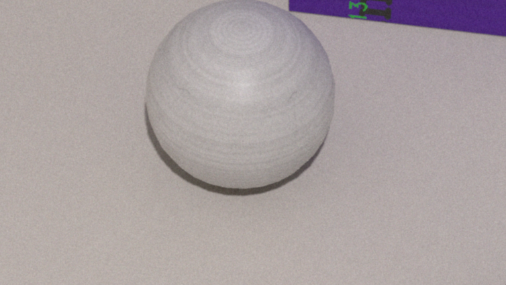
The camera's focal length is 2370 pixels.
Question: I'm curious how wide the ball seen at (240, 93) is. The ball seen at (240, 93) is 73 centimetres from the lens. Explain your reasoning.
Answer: Depth ≈ 73.0 cm (given)
Edges: (174, 160), (307, 27)
Span in the image = √((307 - 174)² + (160 - 27)²) = 188 px
Real span = depth × span in the image / focal length = 73.0 × 188 / 2370 = 5.8 cm
